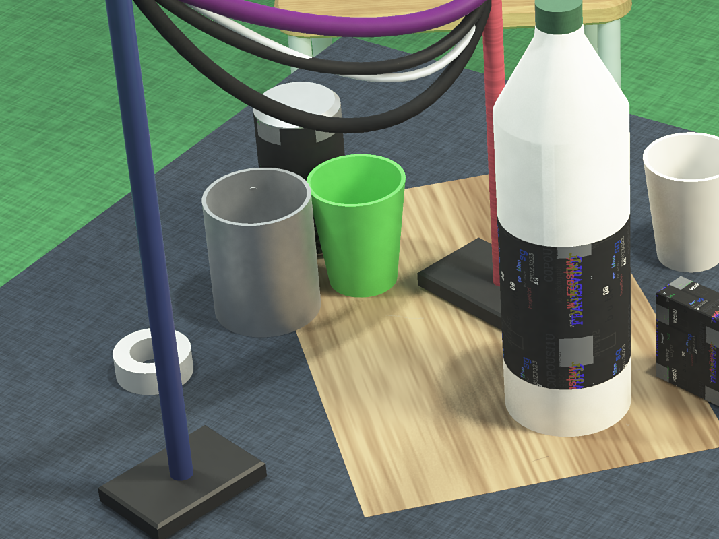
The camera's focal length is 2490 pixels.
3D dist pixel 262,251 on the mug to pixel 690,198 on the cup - 0.31 m
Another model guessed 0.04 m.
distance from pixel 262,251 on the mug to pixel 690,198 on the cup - 0.31 m
